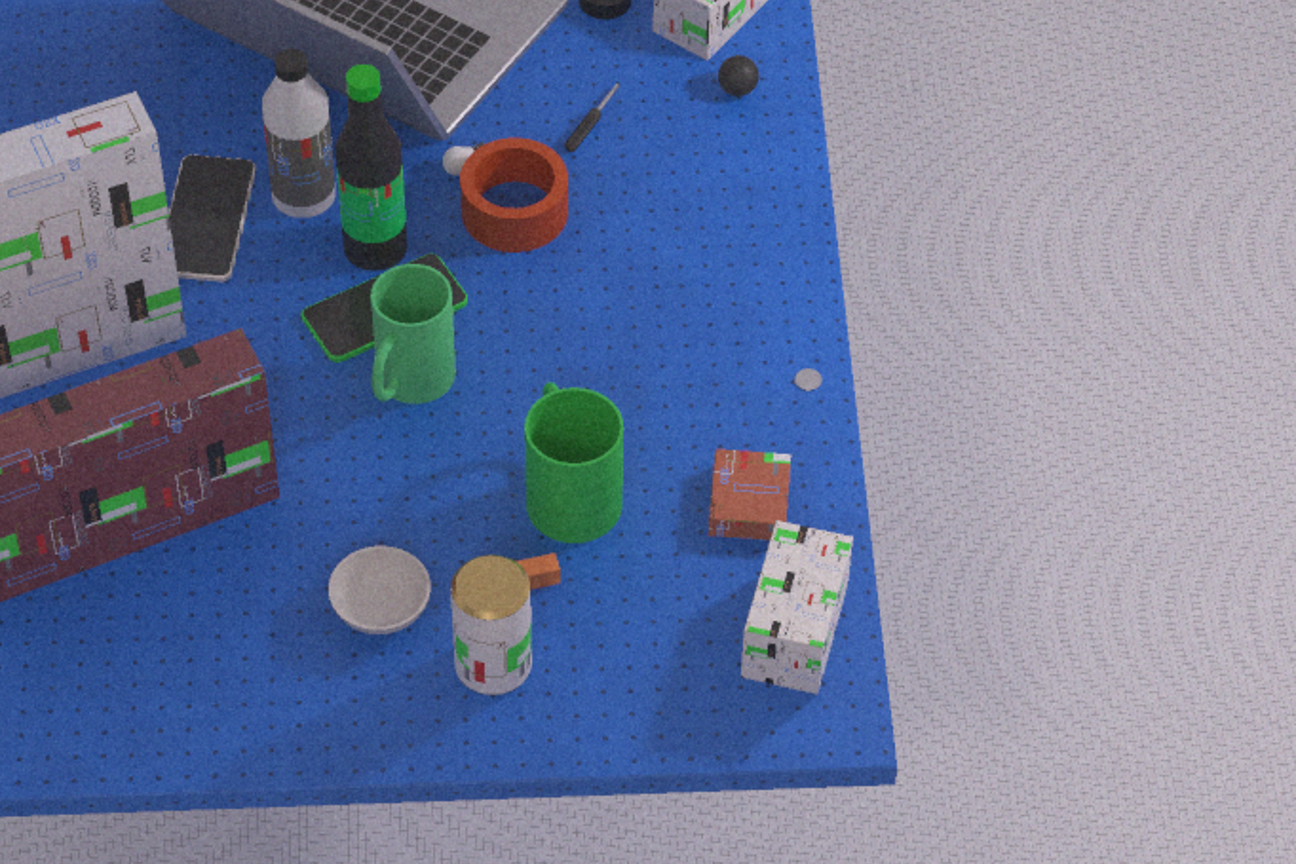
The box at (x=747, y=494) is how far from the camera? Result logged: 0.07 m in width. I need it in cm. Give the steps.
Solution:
Real span ~ 7.0 cm (your figure)
Edge pixels: (711, 492), (787, 498)
Span in the image = sqrt((787 - 711)**2 + (498 - 492)**2) = 76 px
Focal length ~ 3440 px
Depth = focal length * real span / span in the image = 3440 * 7.0 / 76 = 316.8 cm
